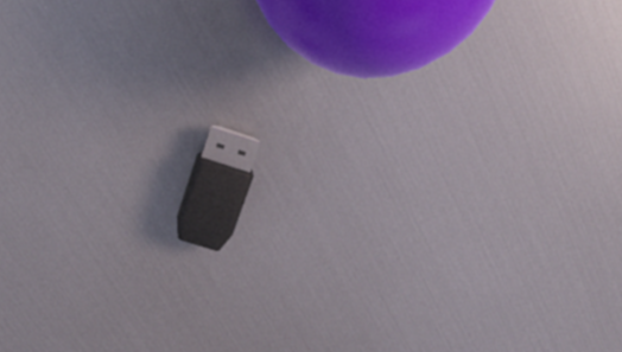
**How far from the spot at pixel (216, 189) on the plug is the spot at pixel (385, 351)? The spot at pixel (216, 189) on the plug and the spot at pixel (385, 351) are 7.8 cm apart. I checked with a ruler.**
7.8 cm

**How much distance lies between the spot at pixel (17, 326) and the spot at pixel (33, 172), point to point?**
approximately 5 cm

